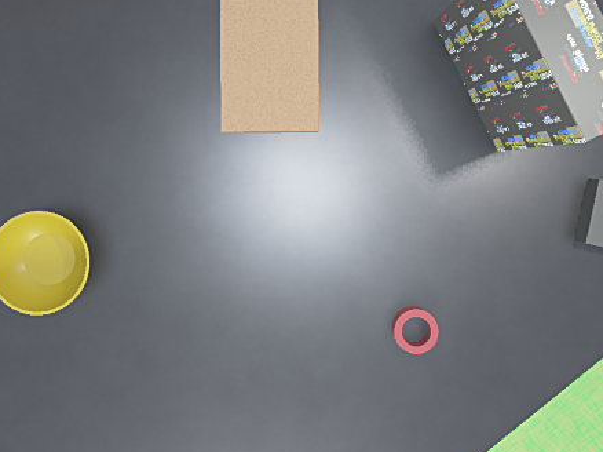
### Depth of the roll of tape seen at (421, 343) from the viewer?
28.2 inches

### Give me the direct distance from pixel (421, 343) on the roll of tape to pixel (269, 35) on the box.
14.8 inches

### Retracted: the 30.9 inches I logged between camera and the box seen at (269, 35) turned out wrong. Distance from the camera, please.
28.3 inches

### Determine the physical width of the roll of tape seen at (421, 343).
2 inches

